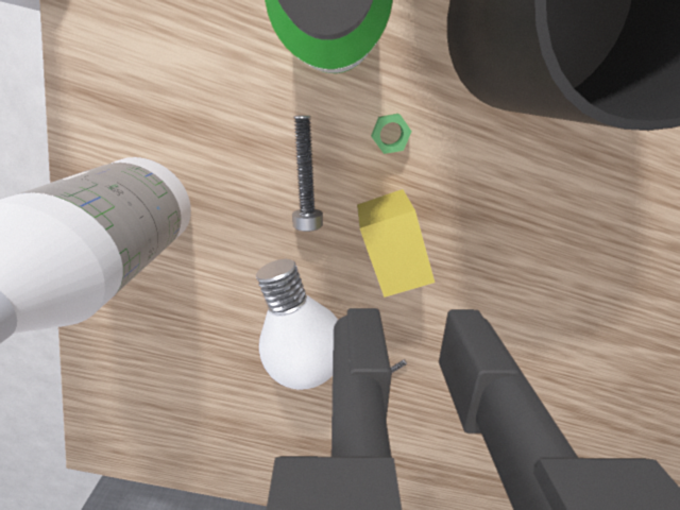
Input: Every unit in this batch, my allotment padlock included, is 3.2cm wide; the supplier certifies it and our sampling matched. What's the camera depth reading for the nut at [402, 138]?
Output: 19.2cm
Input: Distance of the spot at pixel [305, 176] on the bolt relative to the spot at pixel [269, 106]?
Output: 4.4cm
